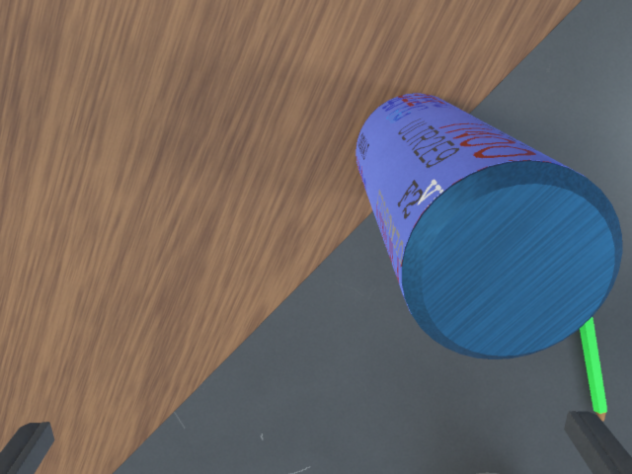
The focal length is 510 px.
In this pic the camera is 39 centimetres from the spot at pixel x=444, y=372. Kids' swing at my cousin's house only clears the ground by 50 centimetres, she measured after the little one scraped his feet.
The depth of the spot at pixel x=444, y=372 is 39 centimetres.
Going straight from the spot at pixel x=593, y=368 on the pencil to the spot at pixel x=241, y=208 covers 29 centimetres.
